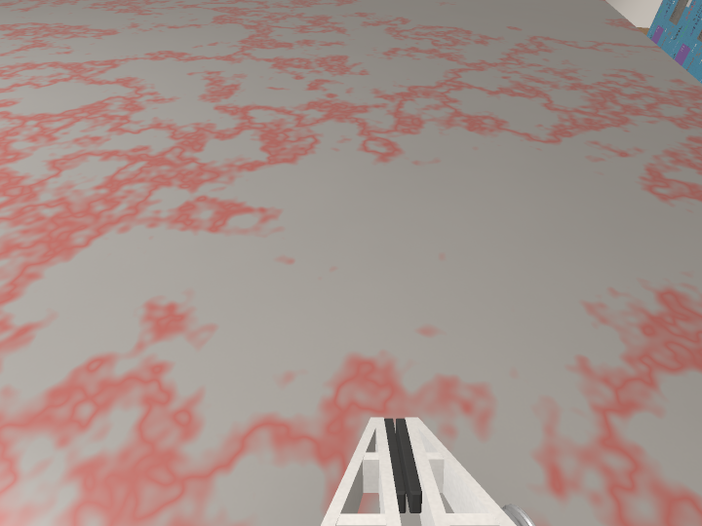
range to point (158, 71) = 0.363 metres
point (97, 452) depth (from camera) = 0.113 metres
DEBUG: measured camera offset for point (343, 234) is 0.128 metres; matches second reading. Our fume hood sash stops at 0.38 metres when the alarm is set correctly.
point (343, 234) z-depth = 0.128 metres
